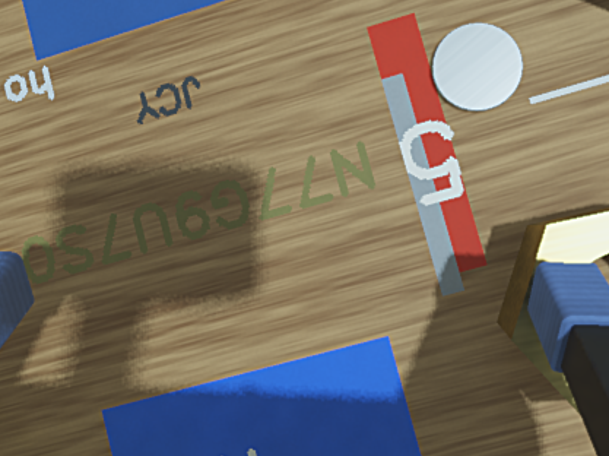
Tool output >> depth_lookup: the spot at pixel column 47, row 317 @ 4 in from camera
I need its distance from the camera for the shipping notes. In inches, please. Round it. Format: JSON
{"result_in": 4}
